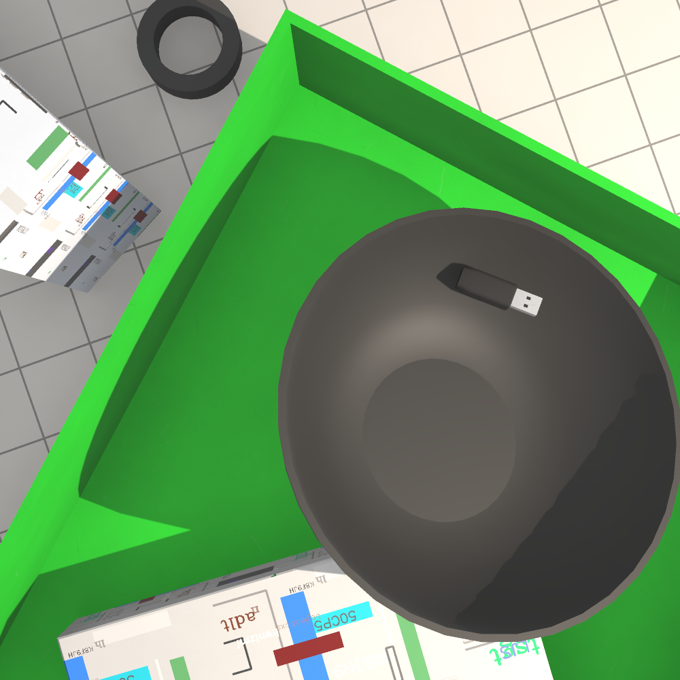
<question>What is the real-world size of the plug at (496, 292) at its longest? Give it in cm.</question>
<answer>~3.6 cm</answer>
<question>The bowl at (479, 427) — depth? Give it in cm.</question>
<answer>~60 cm</answer>
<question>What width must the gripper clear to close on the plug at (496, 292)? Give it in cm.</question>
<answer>~1.2 cm</answer>
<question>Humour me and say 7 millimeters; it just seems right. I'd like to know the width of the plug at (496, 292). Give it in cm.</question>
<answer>~1.2 cm</answer>
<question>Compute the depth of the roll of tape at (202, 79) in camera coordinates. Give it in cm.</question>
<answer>~63.1 cm</answer>
